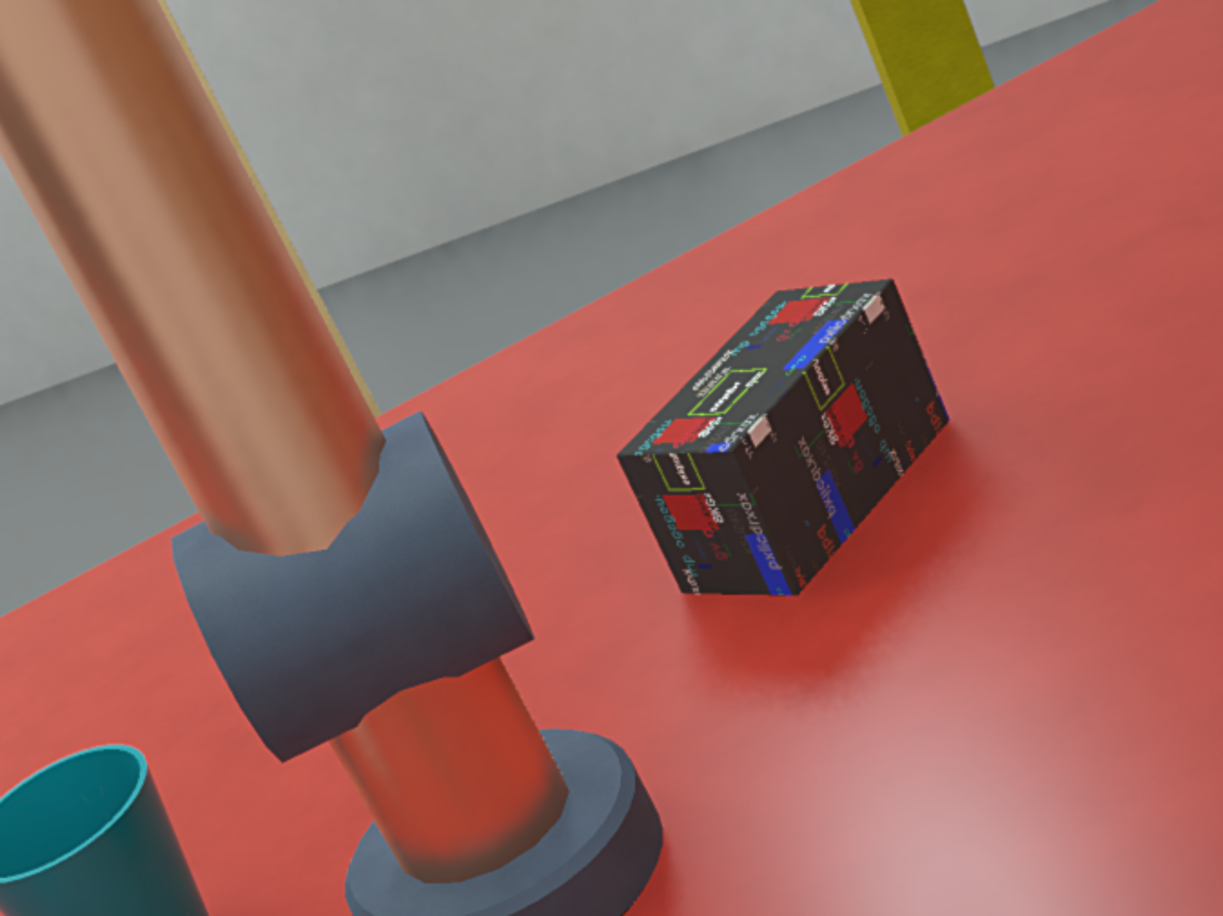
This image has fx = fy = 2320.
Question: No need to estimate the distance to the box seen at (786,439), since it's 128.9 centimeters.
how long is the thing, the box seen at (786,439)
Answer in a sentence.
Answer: The span of the box seen at (786,439) along its longest direction is 20 centimeters.

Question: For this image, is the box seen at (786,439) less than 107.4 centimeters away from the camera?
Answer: No.

